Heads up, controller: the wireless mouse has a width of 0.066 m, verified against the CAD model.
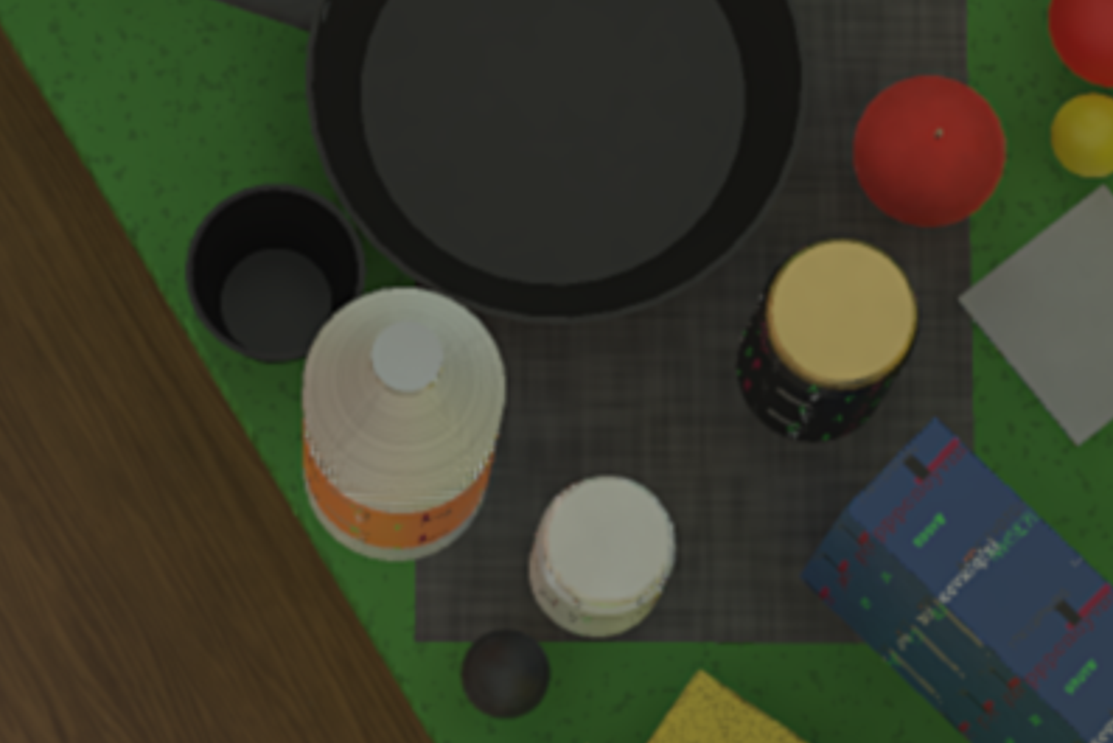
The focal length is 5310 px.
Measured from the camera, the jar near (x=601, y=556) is 2.43 m away.
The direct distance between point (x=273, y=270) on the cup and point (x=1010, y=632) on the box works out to 0.44 m.
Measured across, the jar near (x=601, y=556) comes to 0.06 m.
